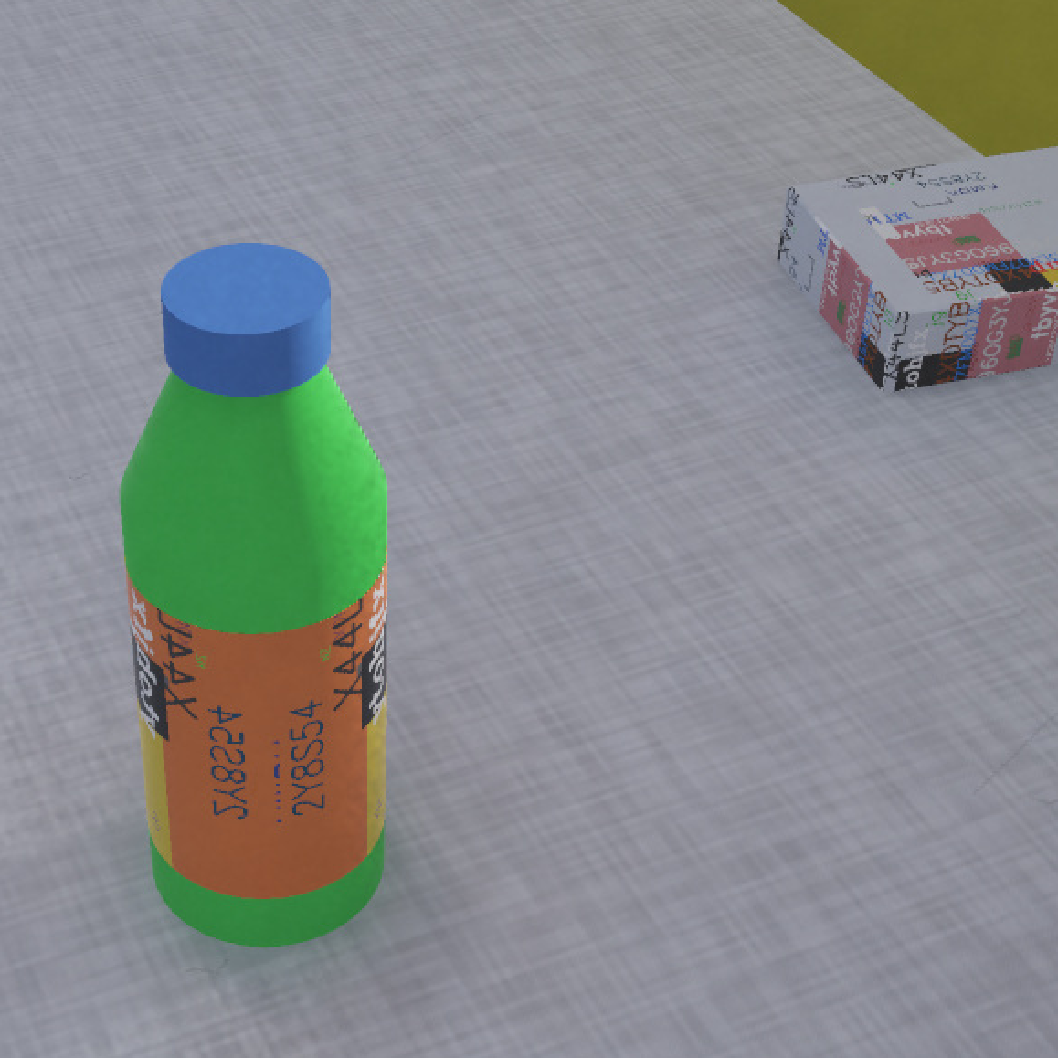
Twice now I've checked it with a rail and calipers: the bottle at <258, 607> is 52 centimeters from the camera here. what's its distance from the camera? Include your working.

Depth = 52.0 cm (your figure)
There's nothing to calculate: the depth is 52.0 cm.
